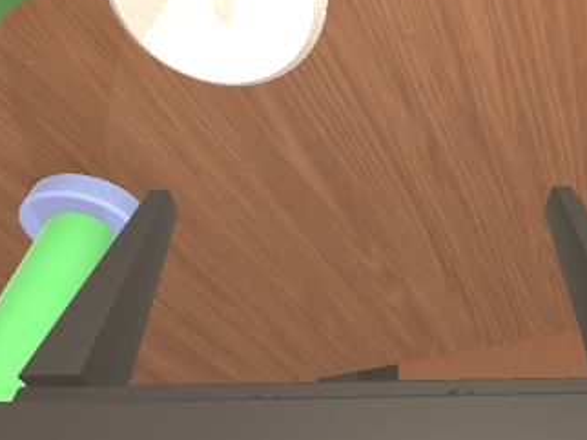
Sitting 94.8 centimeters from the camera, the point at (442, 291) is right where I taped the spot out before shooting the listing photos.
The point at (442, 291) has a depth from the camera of 94.8 centimeters.
